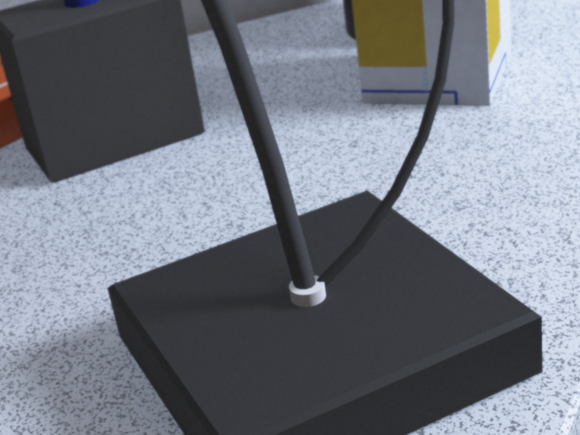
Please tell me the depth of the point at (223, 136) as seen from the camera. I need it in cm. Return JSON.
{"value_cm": 55.2}
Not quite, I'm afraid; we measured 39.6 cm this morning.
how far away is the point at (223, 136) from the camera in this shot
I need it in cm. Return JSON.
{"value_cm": 39.6}
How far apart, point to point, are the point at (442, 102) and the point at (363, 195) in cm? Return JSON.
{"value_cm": 10.4}
